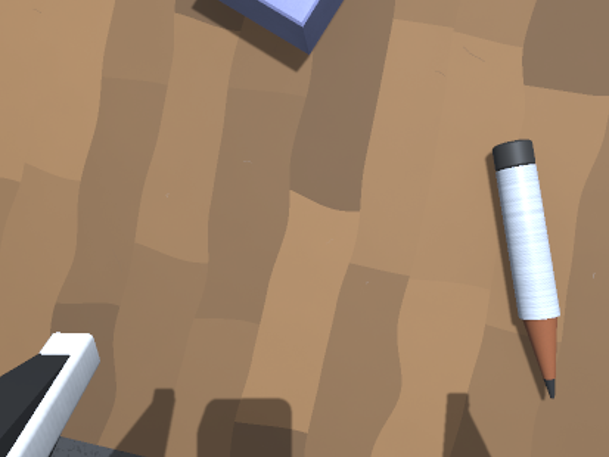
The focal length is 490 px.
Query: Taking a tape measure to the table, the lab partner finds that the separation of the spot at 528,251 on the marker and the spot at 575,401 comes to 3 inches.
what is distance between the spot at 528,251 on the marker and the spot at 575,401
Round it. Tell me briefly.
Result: 3 inches, as you mentioned.
